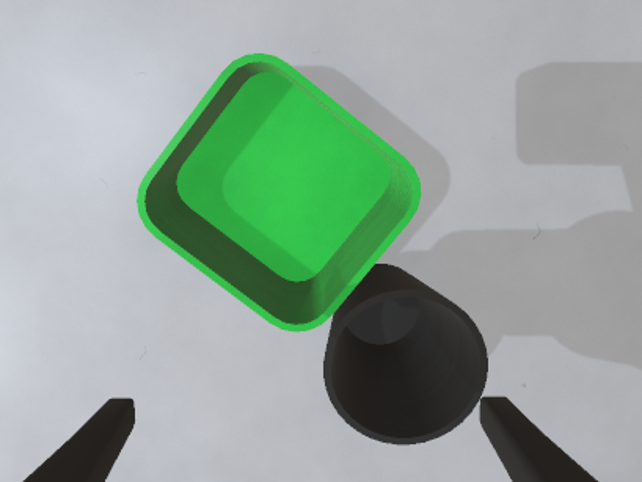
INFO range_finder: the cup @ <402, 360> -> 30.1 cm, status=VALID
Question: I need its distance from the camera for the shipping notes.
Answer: 30.1 cm

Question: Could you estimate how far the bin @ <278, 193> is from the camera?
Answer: 30.1 cm

